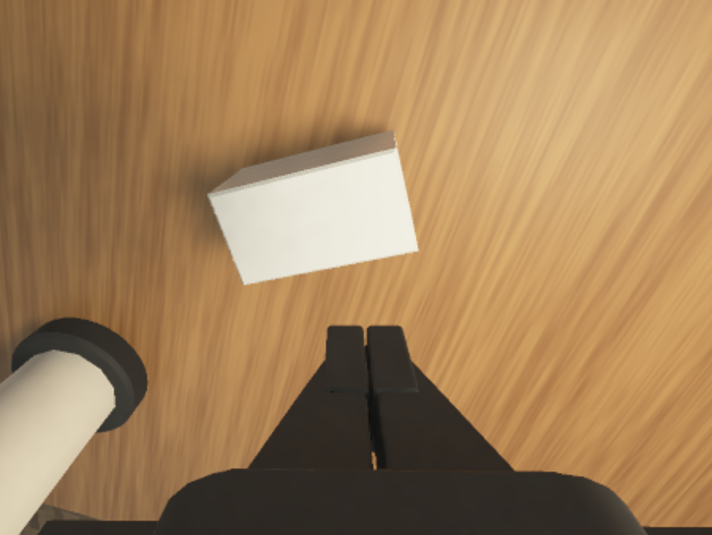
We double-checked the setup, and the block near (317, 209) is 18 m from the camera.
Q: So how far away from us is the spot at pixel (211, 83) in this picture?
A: 20.3 cm
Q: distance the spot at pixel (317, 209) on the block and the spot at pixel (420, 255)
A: 8.7 cm
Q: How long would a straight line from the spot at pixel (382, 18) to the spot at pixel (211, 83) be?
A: 9.2 cm
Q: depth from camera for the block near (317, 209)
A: Roughly 17.6 cm. The 18 m figure must have the wrong number or unit.
